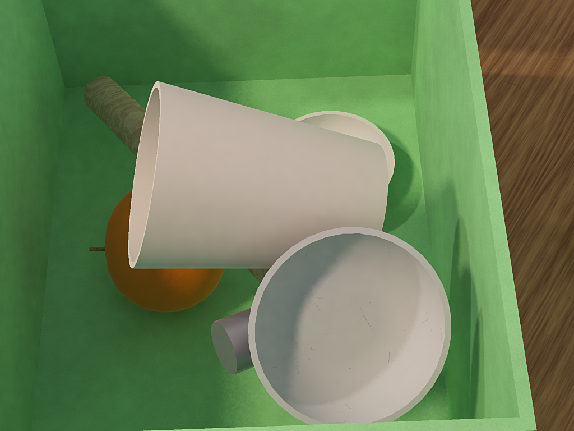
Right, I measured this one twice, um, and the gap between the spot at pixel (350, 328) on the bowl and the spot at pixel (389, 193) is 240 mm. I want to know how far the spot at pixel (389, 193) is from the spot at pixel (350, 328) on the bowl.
240 mm
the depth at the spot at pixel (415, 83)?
826 mm
